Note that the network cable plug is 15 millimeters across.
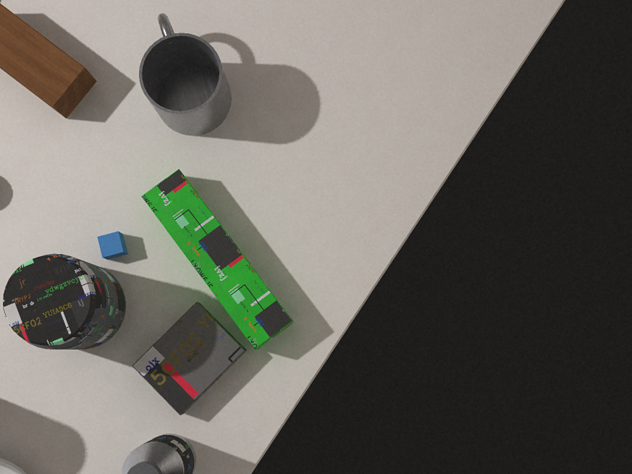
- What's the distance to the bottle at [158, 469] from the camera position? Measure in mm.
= 771
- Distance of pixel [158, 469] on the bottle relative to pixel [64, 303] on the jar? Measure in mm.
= 169
